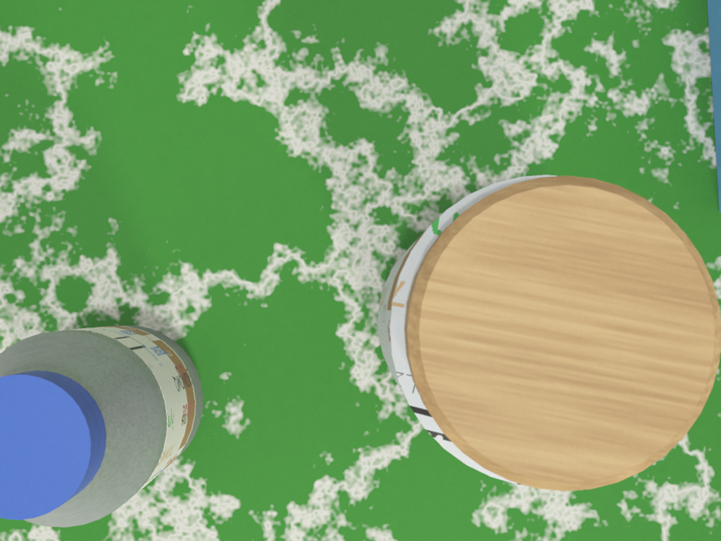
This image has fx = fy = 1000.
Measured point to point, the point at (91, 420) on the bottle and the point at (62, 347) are 2.8 cm apart.
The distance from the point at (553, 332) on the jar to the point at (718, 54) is 16.4 cm.
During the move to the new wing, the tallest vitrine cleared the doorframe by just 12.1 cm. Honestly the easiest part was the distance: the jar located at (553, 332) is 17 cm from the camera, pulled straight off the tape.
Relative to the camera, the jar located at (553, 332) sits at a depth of 17 cm.
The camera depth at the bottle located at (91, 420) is 19.9 cm.
